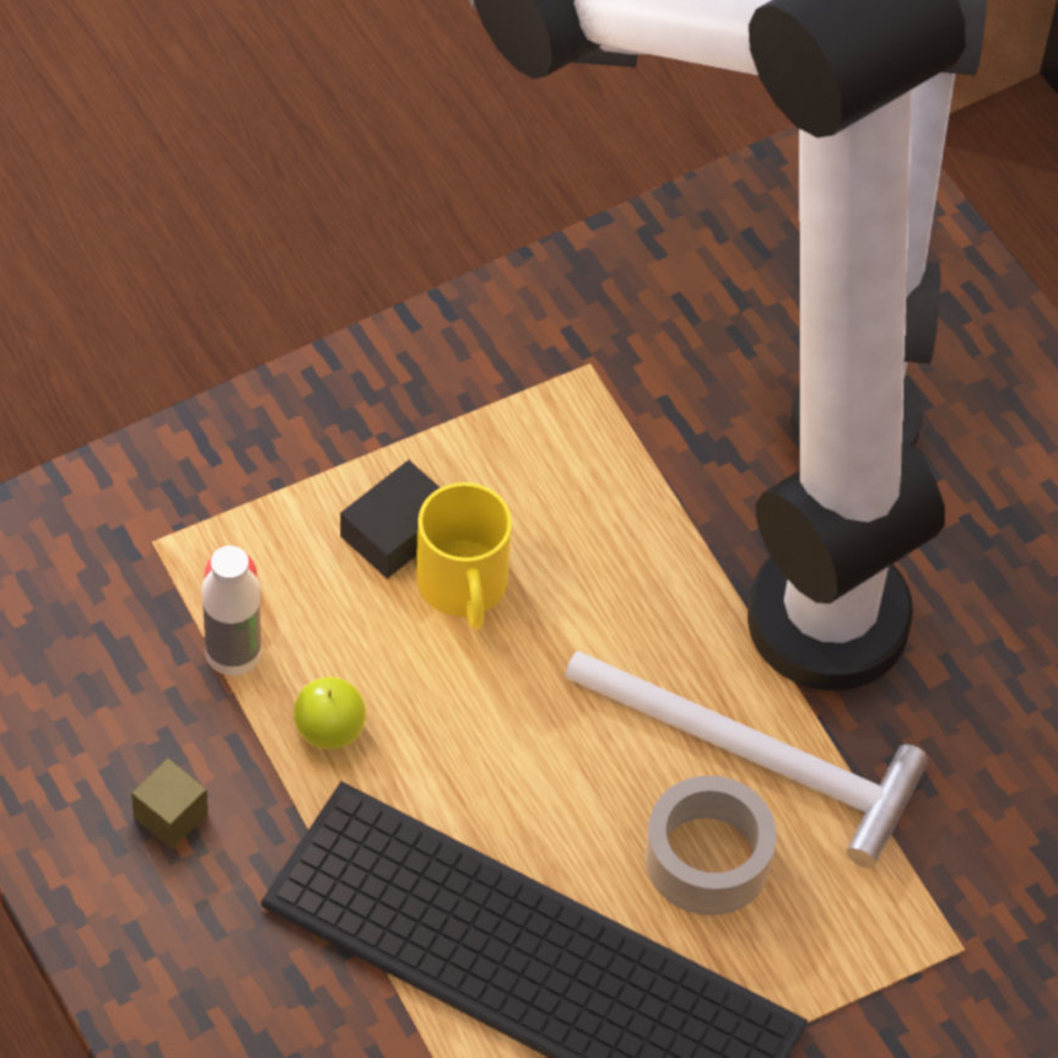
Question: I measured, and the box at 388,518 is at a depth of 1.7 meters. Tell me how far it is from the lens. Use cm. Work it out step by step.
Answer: Distance ≈ 170.0 cm (given)
There's nothing to calculate: the depth is 170.0 cm.
